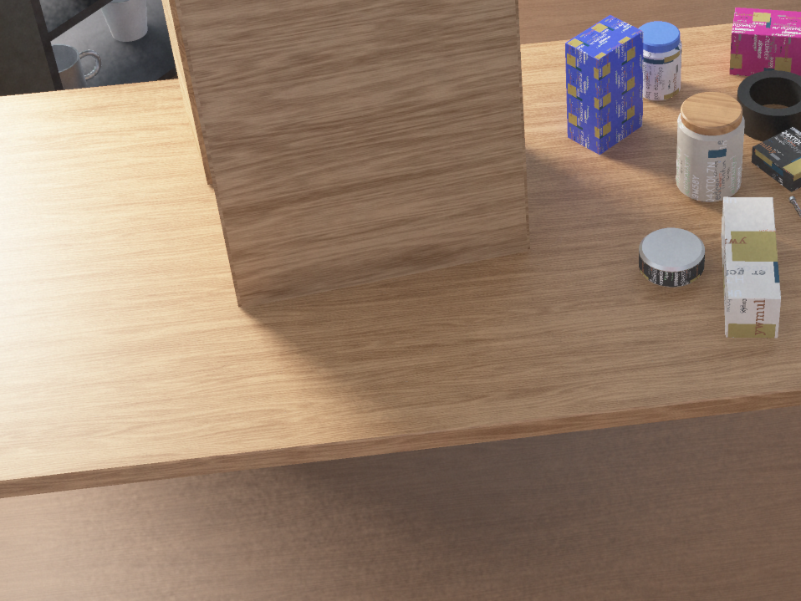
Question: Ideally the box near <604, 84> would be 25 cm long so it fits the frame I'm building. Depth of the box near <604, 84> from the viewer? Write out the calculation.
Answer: Actual span ≈ 18.6 cm
Opposite edges: (604, 18), (604, 151)
Apparent span = 151 - 18 = 133 px
Focal length ≈ 1690 px
Distance from the camera = focal length · actual span / apparent span = 1690 · 18.6 / 133 = 236.3 cm
